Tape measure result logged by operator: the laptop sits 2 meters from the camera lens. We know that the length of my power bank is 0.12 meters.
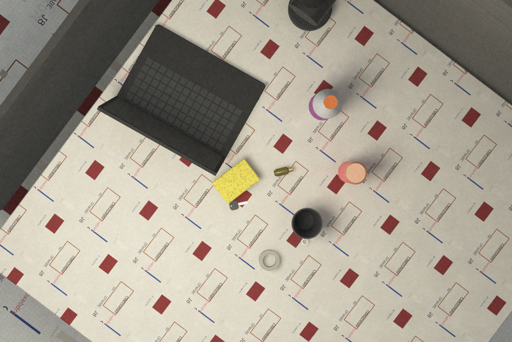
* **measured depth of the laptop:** 2 meters
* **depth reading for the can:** 1.9 meters
